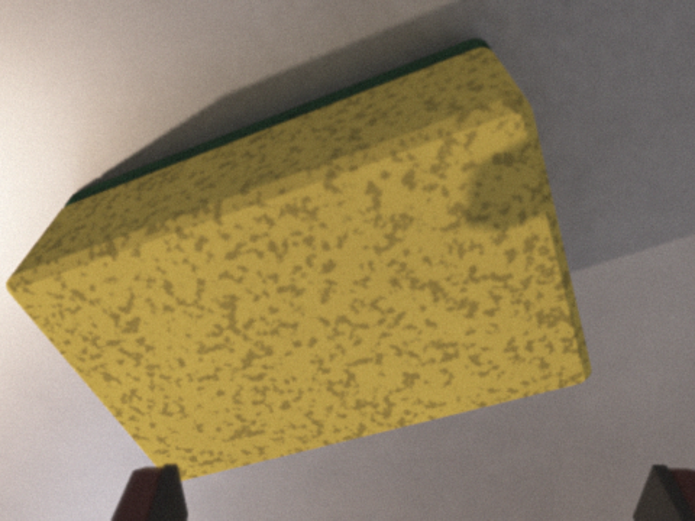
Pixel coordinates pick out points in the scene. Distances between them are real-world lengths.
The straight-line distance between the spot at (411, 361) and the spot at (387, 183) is 0.041 metres.
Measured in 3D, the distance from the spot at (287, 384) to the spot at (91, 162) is 0.069 metres.
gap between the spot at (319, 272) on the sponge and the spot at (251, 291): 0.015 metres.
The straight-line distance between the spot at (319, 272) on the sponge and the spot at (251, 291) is 0.015 metres.
